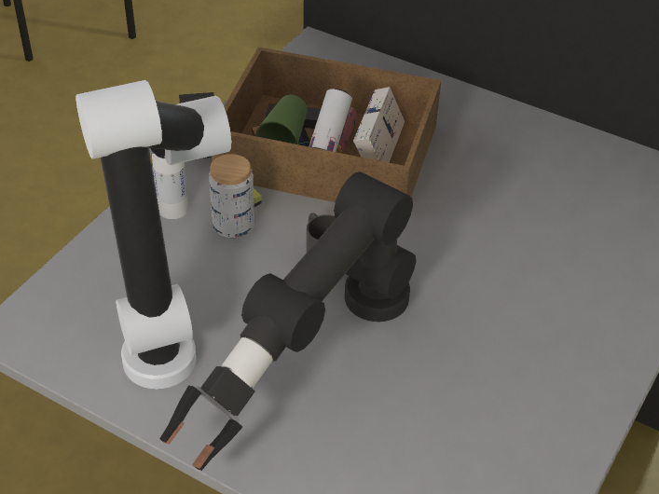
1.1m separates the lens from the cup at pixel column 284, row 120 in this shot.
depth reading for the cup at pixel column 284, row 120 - 1.1m
